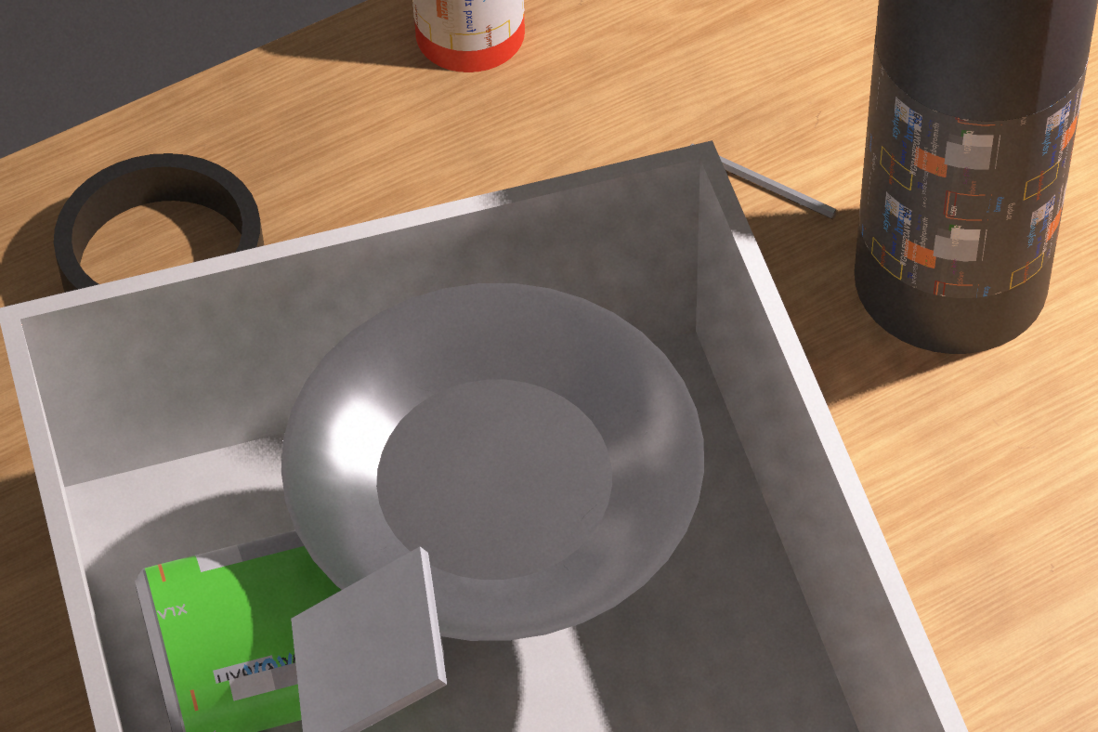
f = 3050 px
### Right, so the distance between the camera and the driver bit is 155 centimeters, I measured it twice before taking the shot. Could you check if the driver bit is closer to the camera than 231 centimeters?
yes

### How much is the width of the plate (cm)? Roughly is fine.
18 centimeters

